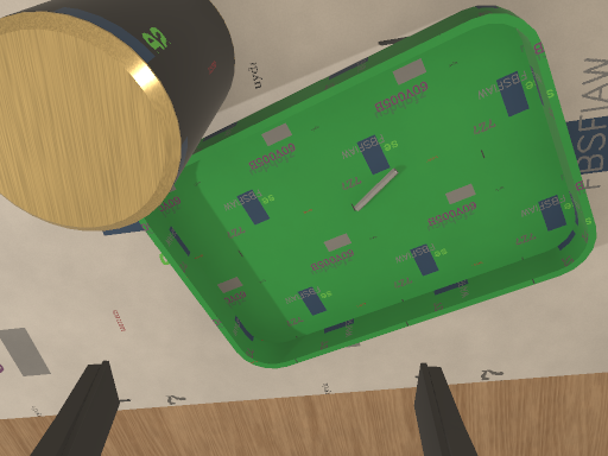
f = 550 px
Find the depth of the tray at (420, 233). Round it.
12 in.
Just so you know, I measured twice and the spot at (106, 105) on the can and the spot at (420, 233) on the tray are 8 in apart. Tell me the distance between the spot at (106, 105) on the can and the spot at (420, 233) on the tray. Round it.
8 in.
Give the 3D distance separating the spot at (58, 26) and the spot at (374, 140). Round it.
7 in.
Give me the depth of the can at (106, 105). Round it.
7 in.
